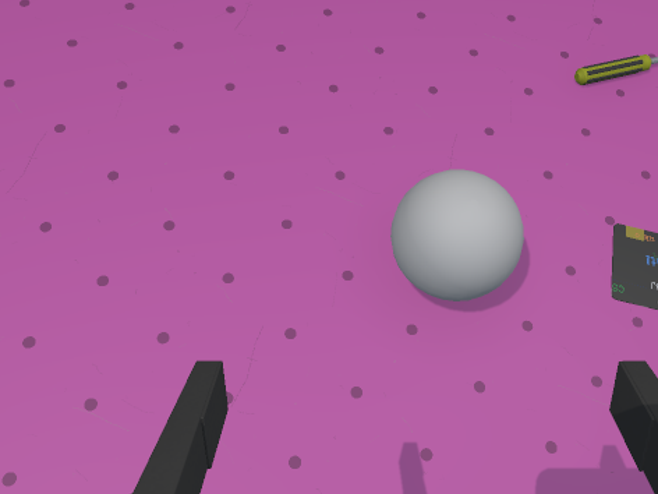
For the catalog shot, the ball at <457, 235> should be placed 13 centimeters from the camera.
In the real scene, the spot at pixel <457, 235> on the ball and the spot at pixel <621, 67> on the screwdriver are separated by 23 centimeters, point to point.
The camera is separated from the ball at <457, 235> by 33 centimeters.
